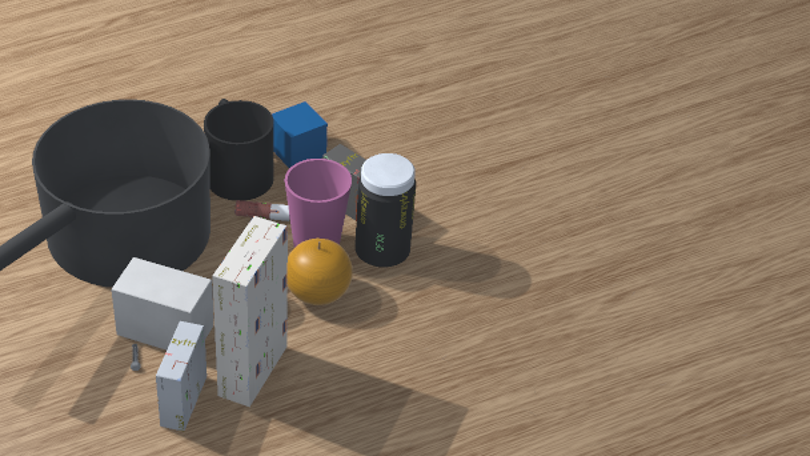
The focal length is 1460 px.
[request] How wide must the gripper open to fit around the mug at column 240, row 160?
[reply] 0.08 meters.
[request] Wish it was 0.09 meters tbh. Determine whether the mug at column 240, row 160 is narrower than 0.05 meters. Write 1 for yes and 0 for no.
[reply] 0
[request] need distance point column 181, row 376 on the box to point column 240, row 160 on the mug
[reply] 0.36 meters.
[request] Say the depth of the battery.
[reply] 1.71 meters.
